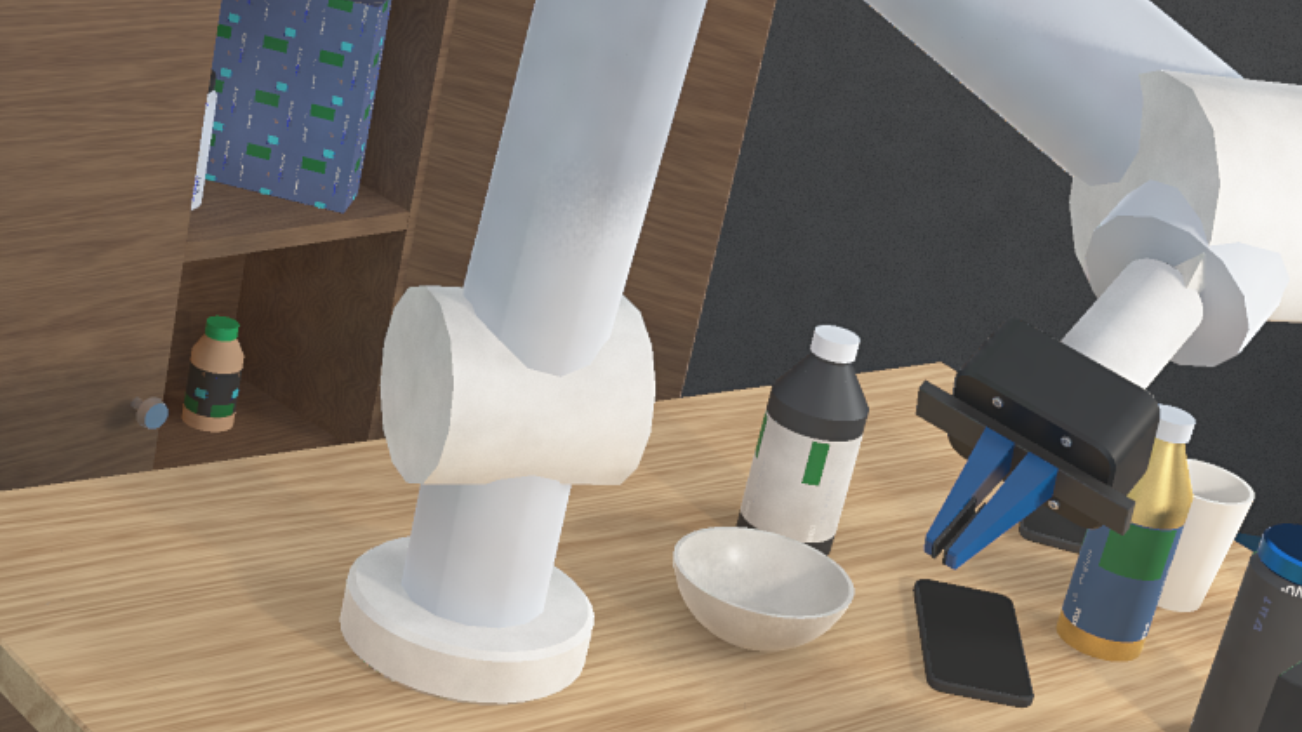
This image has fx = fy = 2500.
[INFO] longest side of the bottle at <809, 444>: 14 centimeters
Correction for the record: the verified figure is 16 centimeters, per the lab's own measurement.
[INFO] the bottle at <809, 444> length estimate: 16 centimeters
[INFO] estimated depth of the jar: 170 centimeters
